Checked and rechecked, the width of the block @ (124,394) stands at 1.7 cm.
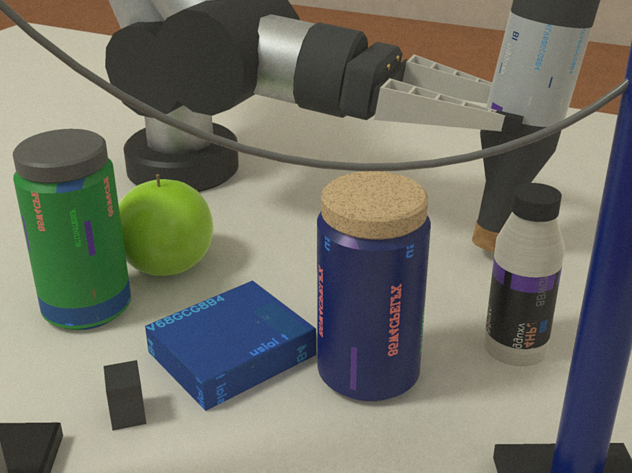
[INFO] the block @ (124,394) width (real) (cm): 1.7
